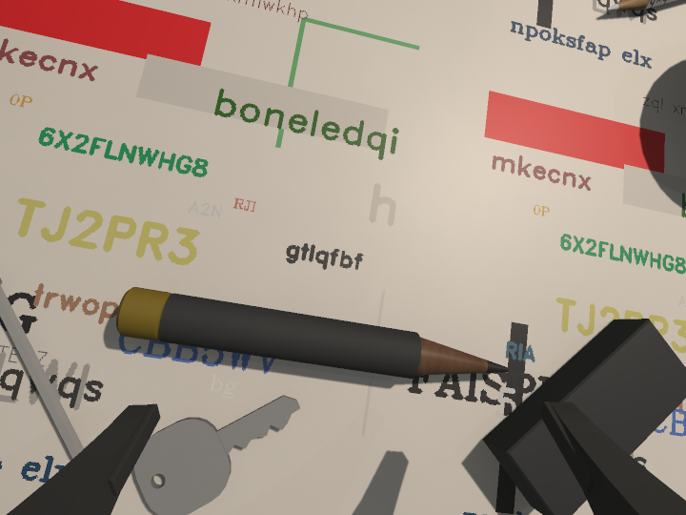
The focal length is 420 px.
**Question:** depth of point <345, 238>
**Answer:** It's about 14.3 cm away.

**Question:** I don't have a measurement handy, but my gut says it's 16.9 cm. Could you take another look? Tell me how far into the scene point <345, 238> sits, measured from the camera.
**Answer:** Point <345, 238> sits about 14.3 cm away.

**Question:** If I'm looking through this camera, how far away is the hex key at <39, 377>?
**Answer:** Estimated at 12 cm.

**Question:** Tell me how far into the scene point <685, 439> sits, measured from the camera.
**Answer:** Somewhere near 15 cm.

